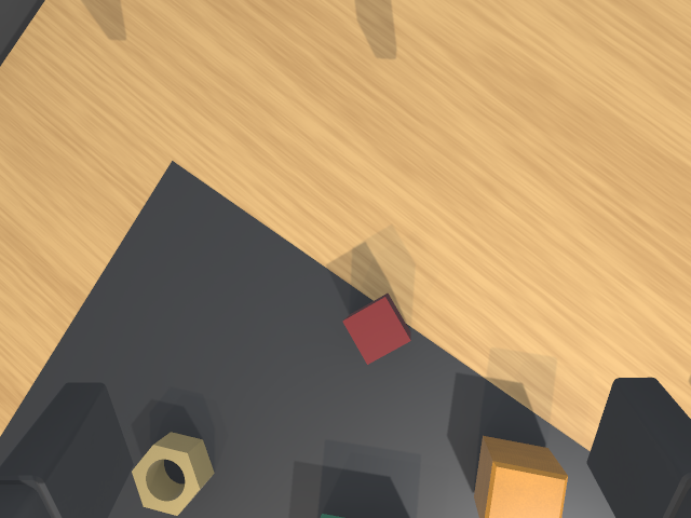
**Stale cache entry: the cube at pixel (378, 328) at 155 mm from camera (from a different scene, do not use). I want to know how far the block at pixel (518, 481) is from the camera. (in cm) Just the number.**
18.9

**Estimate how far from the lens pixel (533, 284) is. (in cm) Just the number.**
21.7

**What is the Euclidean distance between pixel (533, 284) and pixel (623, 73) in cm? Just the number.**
10.6

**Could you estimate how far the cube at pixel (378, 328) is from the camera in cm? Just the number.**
20.5

